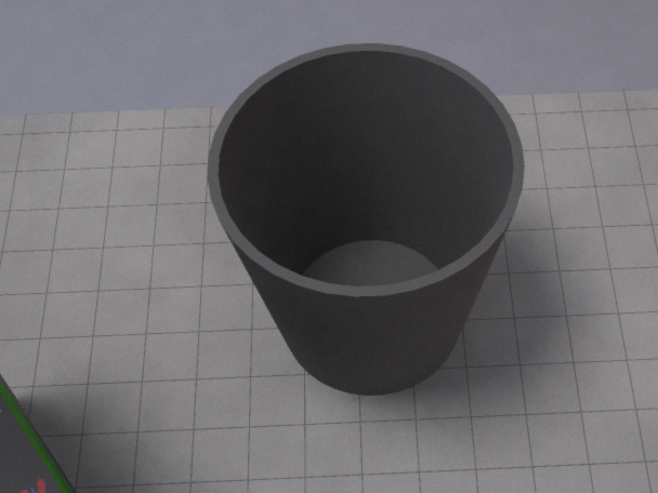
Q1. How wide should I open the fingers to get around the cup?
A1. 8.3 centimetres wide.

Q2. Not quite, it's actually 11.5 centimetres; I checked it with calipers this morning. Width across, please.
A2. According to the information above, 11.5 centimetres.

